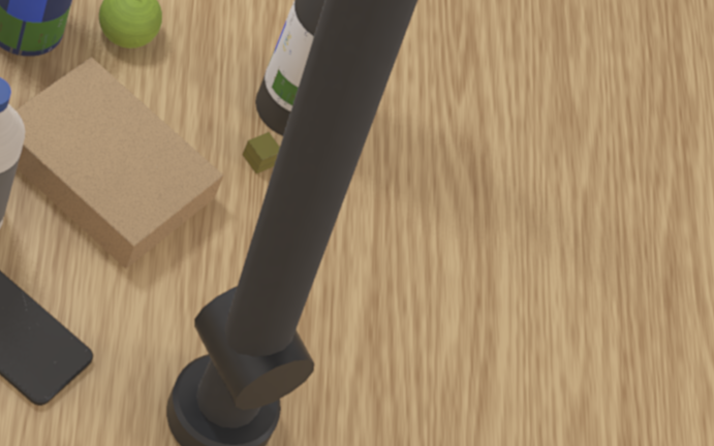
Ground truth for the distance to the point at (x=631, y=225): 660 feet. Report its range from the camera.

Roughly 6.6 feet. The 660 feet figure must have the wrong number or unit.

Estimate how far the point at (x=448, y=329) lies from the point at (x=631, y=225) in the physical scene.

roughly 0.8 feet

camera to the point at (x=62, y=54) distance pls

Roughly 6.3 feet from the viewpoint.

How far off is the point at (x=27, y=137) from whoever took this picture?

The depth is 5.9 feet.

